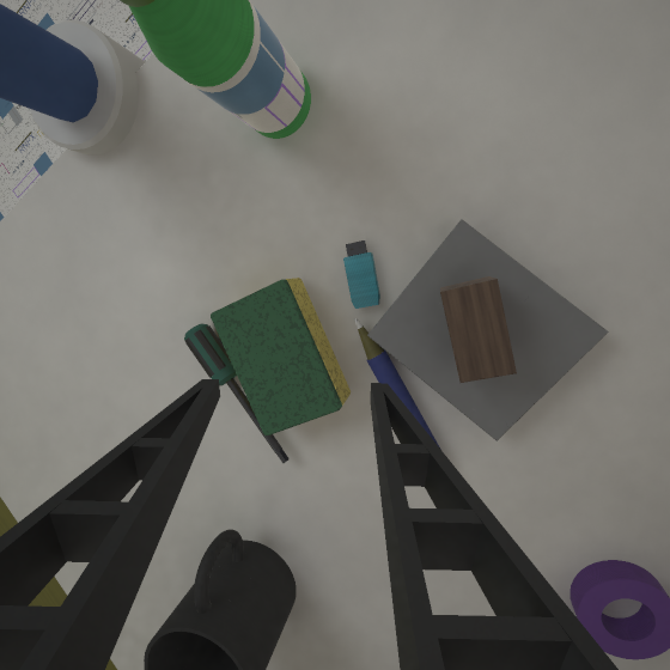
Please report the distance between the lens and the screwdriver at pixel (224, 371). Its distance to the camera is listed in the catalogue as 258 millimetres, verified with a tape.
The depth is 258 millimetres.
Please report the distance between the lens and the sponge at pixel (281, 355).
That's 233 millimetres.
